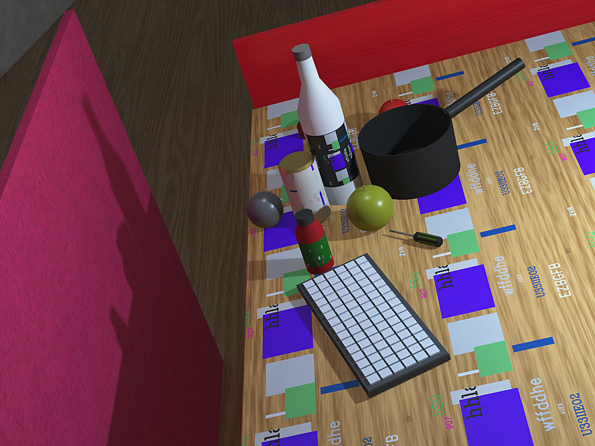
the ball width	0.07 m.
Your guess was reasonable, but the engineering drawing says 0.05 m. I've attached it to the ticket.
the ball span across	0.05 m.
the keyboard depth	1.23 m.
